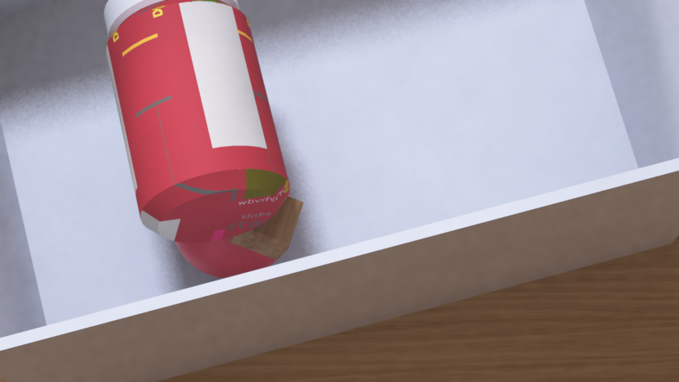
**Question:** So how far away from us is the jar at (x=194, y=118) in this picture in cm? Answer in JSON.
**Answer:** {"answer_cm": 62.7}

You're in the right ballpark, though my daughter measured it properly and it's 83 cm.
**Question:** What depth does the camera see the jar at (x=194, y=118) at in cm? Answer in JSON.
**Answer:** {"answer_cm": 83}

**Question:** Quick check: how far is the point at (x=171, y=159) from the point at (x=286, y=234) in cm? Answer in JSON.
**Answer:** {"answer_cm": 10.1}

